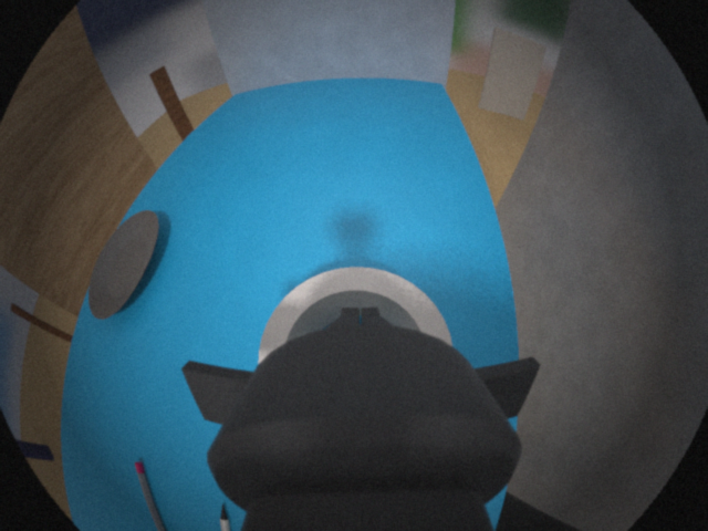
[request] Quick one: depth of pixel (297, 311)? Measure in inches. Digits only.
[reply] 5.1
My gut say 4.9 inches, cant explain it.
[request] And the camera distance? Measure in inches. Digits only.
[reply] 5.1
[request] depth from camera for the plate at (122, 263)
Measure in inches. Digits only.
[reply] 8.5
